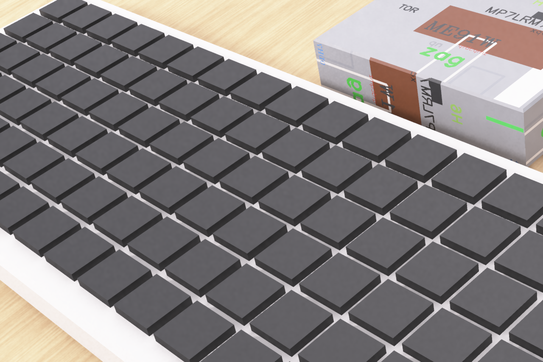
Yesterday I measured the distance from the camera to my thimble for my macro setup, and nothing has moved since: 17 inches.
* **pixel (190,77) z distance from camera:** 16 inches
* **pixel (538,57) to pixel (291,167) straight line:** 4 inches
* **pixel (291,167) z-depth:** 13 inches
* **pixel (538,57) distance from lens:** 14 inches
